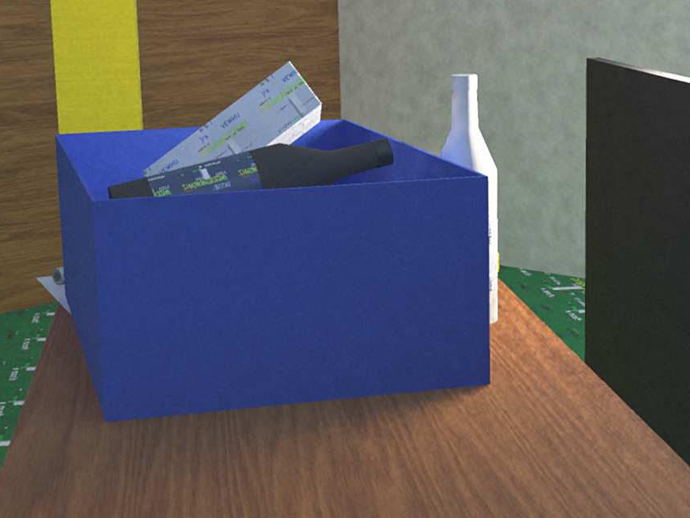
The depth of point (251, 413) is 1.5 meters.
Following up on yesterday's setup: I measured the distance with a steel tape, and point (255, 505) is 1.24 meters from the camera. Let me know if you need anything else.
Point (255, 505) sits 1.24 meters from the camera.
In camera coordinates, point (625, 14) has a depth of 4.73 meters.
